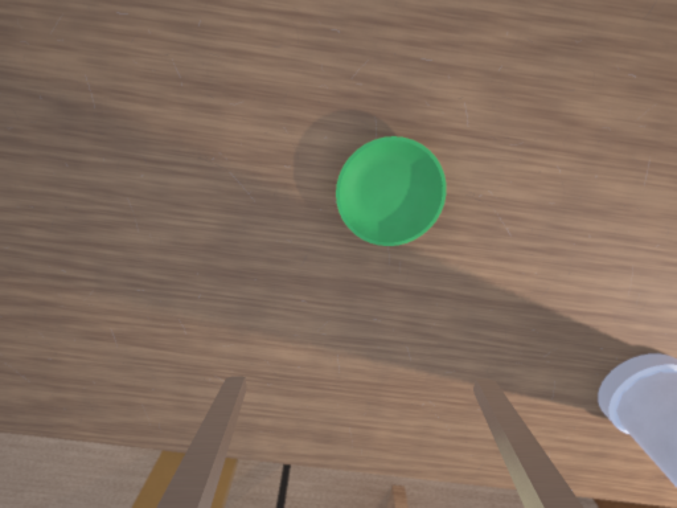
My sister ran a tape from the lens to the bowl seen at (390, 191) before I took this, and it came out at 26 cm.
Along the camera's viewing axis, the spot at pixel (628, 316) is 29.7 cm out.
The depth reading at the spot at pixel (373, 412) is 33.5 cm.
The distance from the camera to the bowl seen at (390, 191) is 26 cm.
